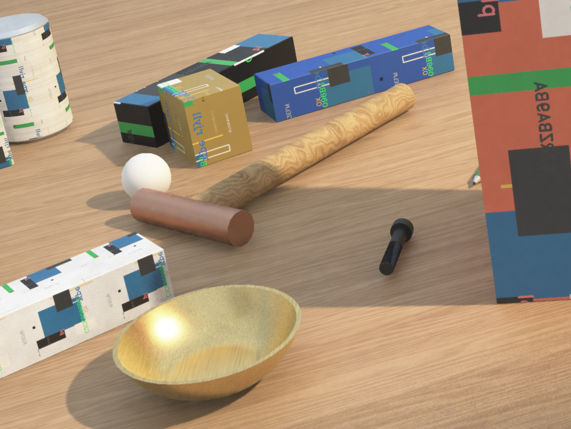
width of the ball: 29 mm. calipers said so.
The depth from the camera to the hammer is 753 mm.
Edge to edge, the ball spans 29 mm.
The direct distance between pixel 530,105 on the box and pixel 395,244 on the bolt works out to 131 mm.
